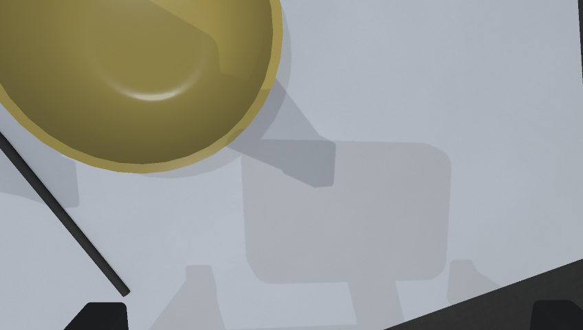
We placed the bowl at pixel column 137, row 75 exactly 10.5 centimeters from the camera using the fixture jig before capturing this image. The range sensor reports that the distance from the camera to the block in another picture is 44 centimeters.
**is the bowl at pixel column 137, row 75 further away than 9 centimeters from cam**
yes

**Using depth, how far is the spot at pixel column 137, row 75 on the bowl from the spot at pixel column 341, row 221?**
~7.3 centimeters

